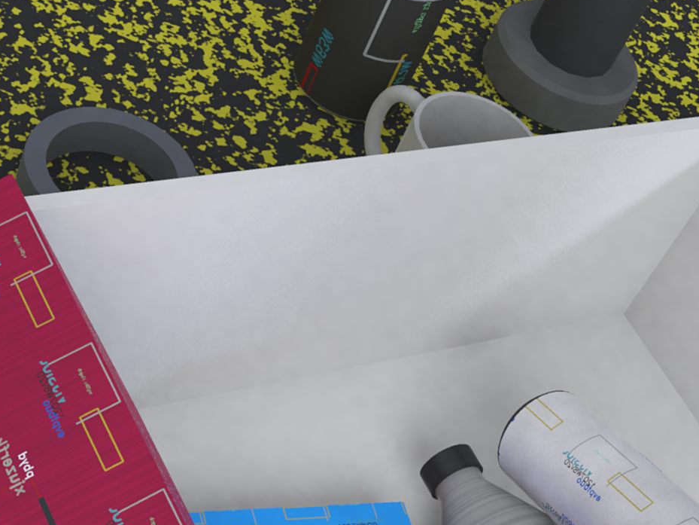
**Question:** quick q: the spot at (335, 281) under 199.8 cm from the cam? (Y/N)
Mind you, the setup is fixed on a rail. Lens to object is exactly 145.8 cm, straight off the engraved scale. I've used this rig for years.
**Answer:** Y

